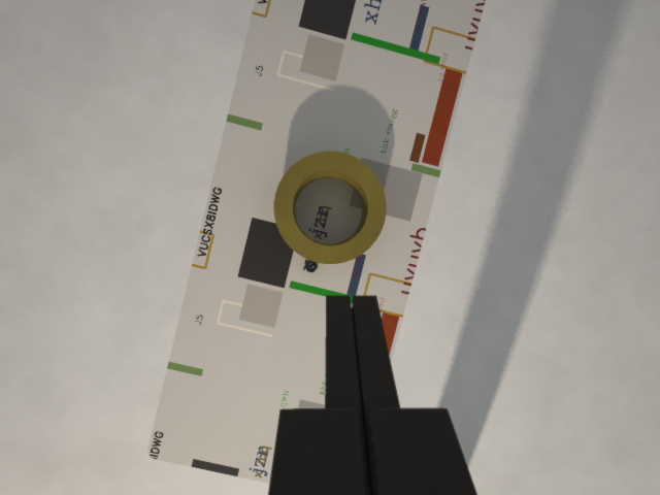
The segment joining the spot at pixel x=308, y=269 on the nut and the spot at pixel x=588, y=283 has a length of 332 mm.
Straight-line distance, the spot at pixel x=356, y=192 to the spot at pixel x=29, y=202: 363 mm.
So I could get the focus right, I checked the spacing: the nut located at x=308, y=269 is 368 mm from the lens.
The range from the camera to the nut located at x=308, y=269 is 368 mm.
